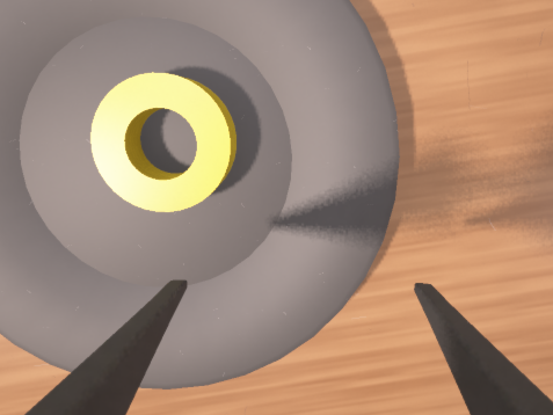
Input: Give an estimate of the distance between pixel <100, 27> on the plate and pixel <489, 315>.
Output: ~24.3 cm
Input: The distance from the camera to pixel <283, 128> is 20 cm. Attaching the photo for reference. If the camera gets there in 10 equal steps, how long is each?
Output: That would be 2 cm.
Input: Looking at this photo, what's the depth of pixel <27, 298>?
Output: The camera is 21.9 cm from pixel <27, 298>.
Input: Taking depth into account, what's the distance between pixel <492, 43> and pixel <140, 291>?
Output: Straight line: 21.2 cm.
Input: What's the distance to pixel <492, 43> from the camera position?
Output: That's 18.9 cm.
